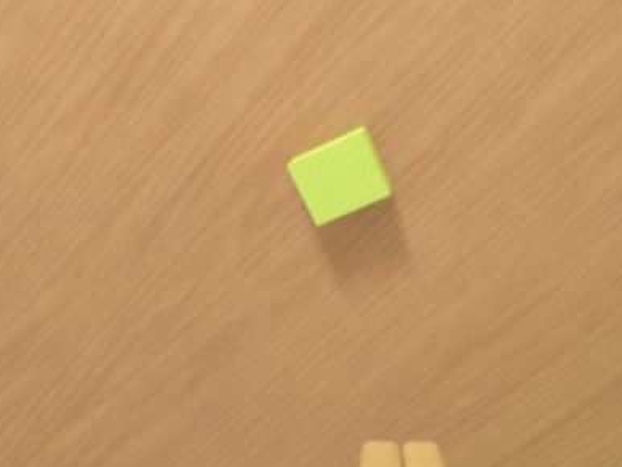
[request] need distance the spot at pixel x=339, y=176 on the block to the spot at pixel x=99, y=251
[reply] They're about 12.7 cm apart.
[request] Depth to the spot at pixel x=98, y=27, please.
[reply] About 25.1 cm from the camera.
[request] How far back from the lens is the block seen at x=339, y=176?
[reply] It's roughly 23.9 cm from the lens.
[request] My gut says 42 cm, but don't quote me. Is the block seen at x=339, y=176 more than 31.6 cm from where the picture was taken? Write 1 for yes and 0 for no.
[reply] 0
